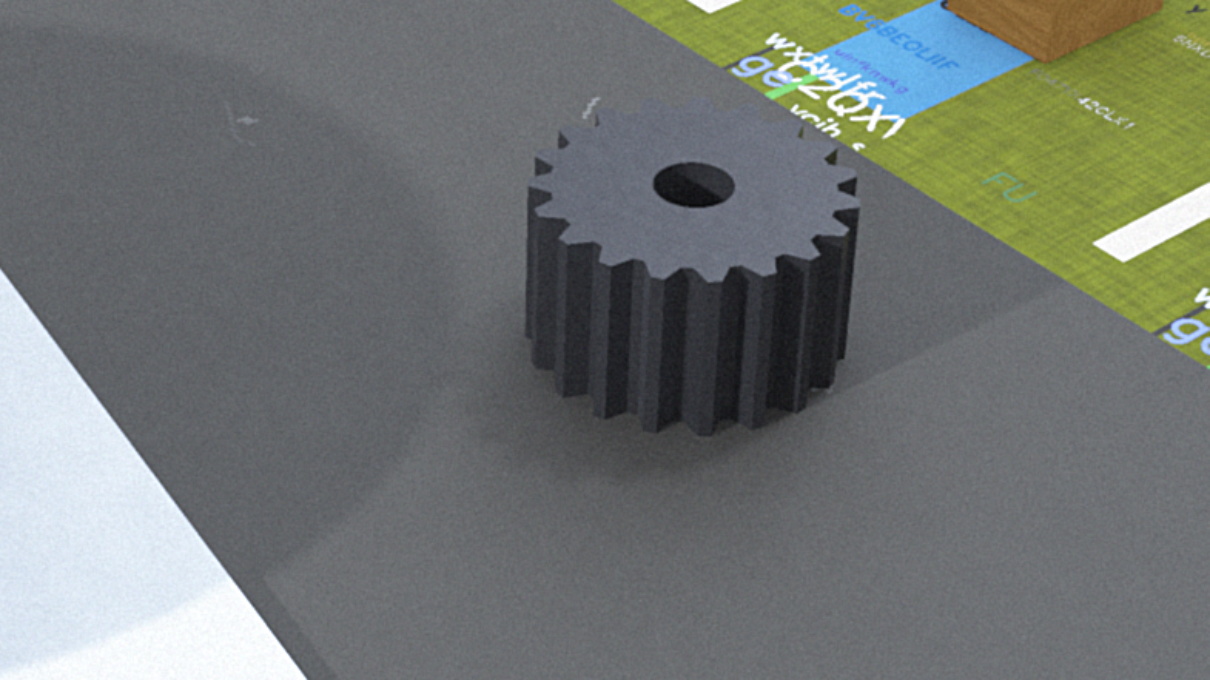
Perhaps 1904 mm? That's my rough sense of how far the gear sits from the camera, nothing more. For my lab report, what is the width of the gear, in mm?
around 41 mm

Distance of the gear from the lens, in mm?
around 357 mm

